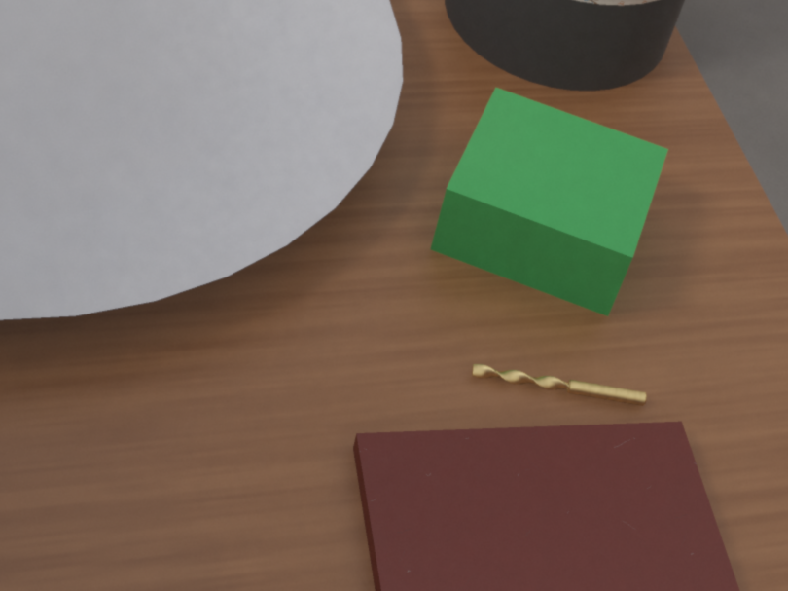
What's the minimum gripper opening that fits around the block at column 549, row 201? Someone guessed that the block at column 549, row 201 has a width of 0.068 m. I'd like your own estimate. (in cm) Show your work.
Depth ≈ 43.7 cm
Edge pixels: (458, 165), (639, 233)
Span in pixels = sqrt((639 - 458)^2 + (233 - 165)^2) = 193 px
Focal length ≈ 1420 px
Actual span = depth * span in pixels / focal length = 43.7 * 193 / 1420 = 5.9 cm
